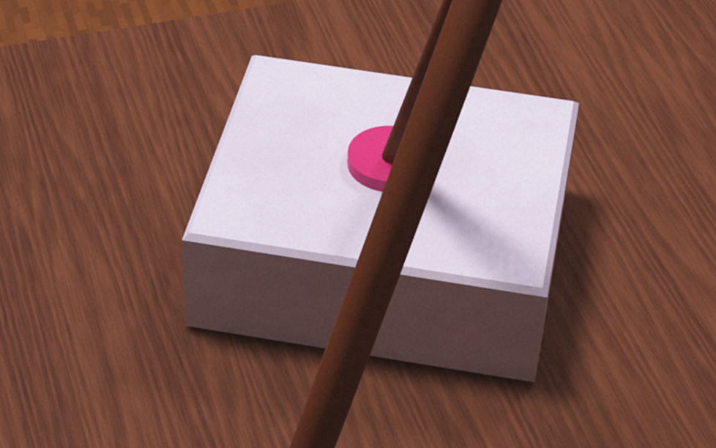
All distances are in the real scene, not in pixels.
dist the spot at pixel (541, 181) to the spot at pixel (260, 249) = 10.3 centimetres
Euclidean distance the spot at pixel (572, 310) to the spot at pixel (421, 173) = 36 centimetres
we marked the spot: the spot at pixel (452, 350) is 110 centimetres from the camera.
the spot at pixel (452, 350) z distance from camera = 110 centimetres
